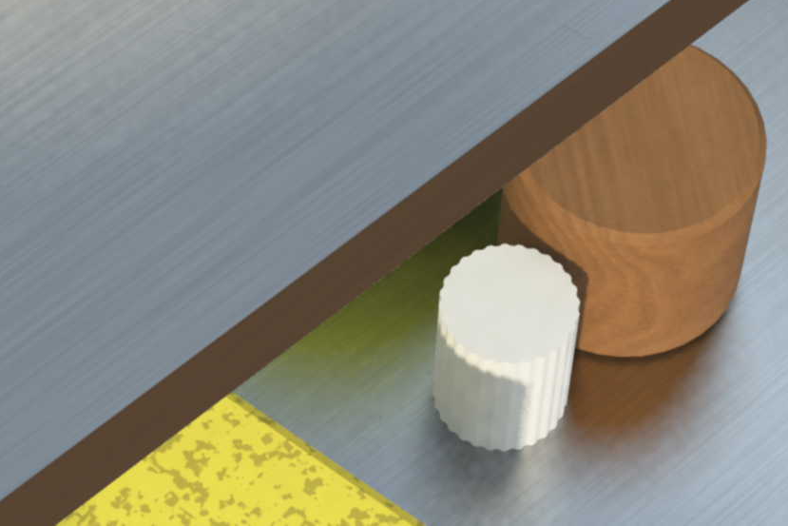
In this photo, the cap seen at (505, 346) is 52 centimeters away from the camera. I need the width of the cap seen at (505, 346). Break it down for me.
Depth = 52.0 cm (given)
Edges: (437, 342), (573, 352)
Size in the image = sqrt((573 - 437)**2 + (352 - 342)**2) = 136 px
Focal length ~ 3310 px
True size = depth * size in the image / focal length = 52.0 * 136 / 3310 = 2.1 cm
